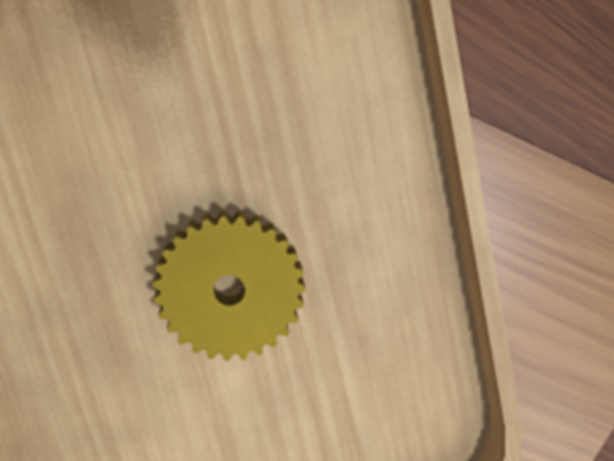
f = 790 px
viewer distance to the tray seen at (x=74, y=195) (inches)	11.5
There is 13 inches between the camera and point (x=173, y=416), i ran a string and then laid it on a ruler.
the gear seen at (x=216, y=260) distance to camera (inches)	11.9
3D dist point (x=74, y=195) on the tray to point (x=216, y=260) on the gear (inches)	2.4
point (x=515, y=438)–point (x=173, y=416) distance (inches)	5.5
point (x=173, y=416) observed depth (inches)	13
